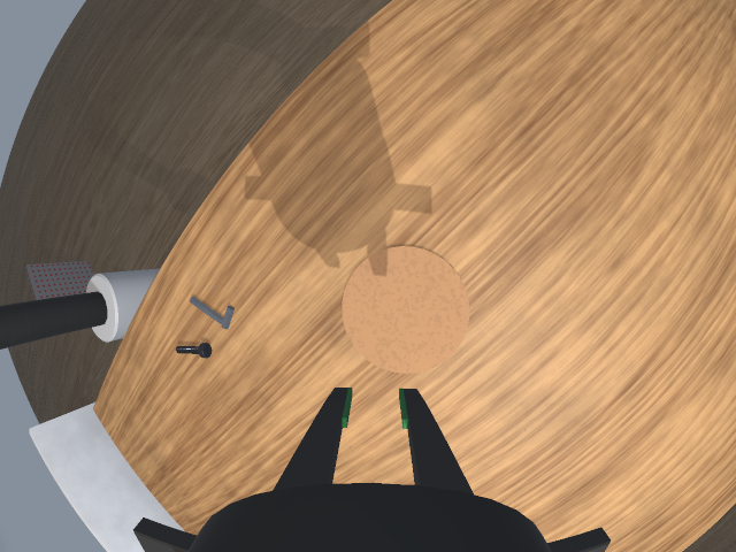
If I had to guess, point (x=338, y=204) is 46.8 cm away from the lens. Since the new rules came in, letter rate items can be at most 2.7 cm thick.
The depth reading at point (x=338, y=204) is 26.3 cm.
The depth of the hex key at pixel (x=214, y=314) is 29.5 cm.
